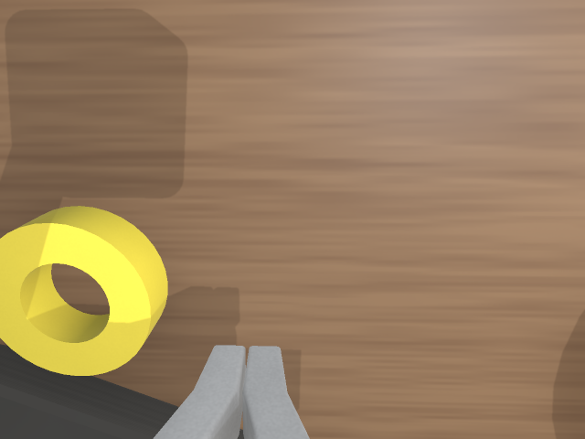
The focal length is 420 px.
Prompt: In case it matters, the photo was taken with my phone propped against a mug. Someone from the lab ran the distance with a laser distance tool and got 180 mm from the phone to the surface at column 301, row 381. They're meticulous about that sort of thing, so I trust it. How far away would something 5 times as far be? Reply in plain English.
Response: It works out to 900 mm.

